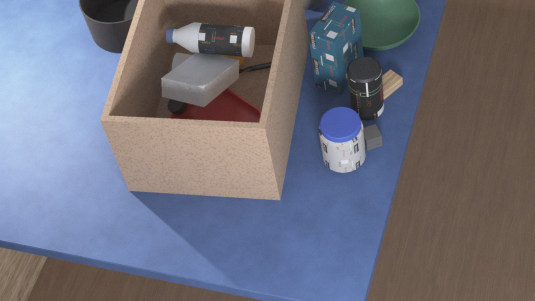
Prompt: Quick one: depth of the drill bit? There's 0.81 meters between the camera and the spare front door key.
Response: 2.19 meters or so.

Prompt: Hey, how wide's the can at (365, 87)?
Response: My estimate is 0.07 meters.

